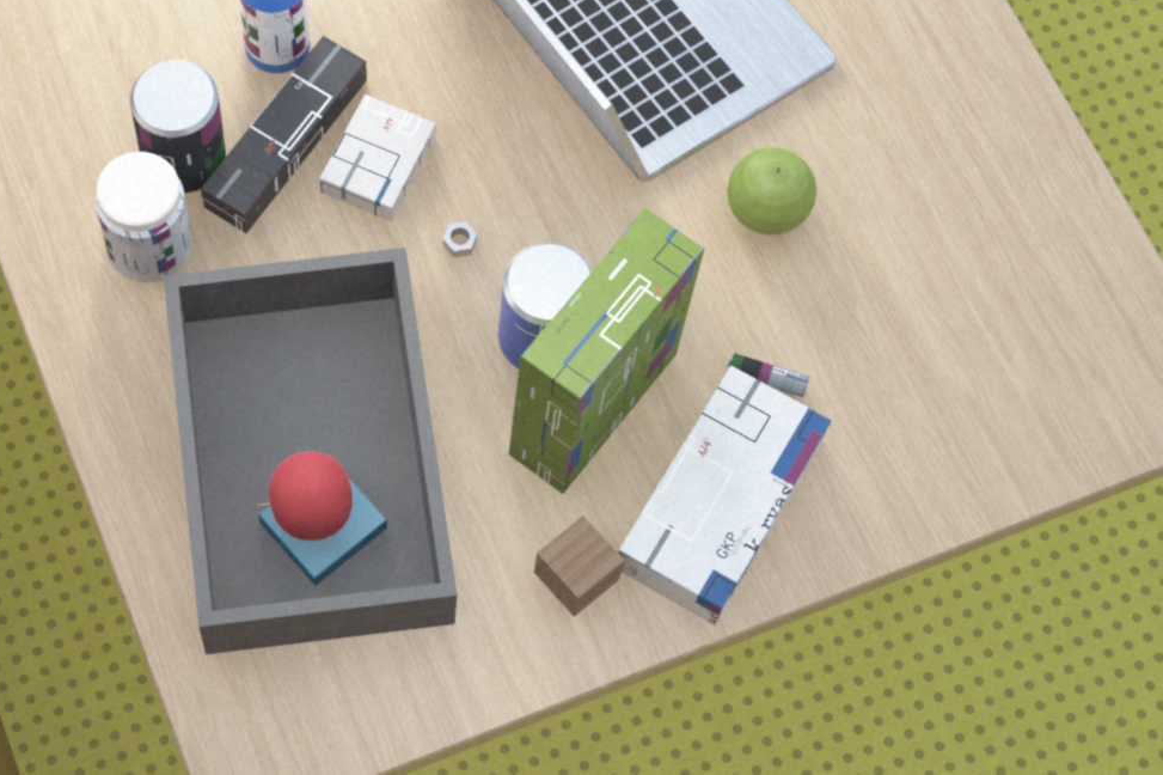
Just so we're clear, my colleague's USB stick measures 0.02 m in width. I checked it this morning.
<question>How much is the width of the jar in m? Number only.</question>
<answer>0.07</answer>
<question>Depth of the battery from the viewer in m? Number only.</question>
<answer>2.01</answer>
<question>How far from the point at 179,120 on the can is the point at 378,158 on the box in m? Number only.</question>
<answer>0.18</answer>
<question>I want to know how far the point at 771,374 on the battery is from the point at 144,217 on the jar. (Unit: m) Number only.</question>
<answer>0.53</answer>
